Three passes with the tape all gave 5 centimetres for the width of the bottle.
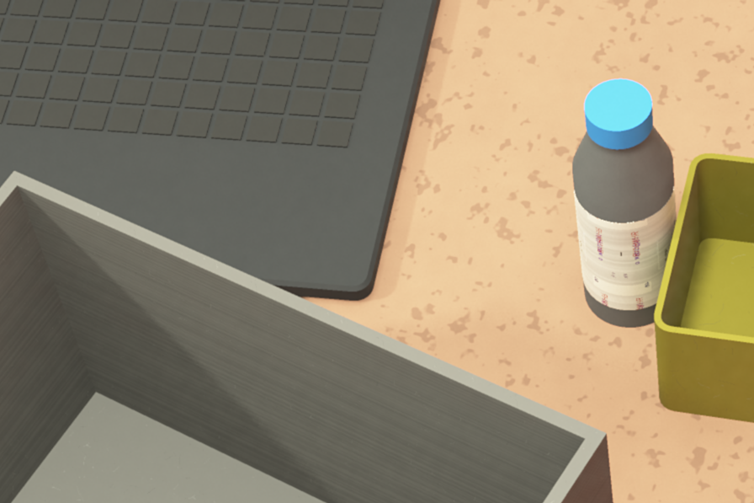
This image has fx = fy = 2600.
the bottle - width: 5 centimetres
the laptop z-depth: 151 centimetres
